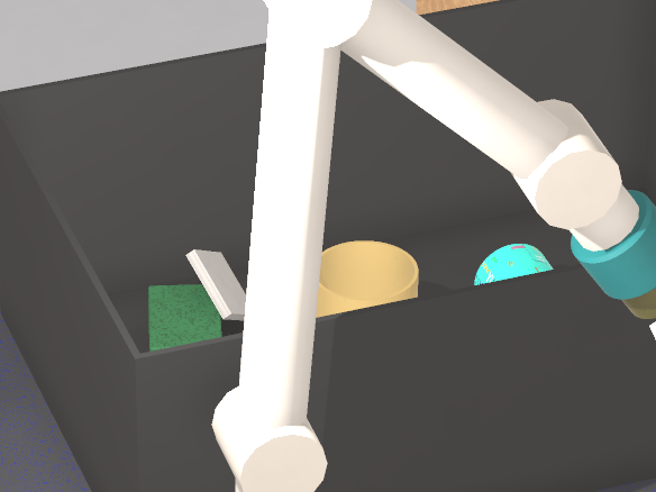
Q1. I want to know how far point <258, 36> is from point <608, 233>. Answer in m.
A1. Approximately 2.31 meters.

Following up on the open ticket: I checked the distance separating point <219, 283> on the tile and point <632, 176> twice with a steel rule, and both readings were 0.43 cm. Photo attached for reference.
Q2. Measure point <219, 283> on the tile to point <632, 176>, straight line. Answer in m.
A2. It looks closer to 0.43 meters, so I'd double-check that 0.43 cm.

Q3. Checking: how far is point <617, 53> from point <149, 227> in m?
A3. Approximately 0.44 meters.

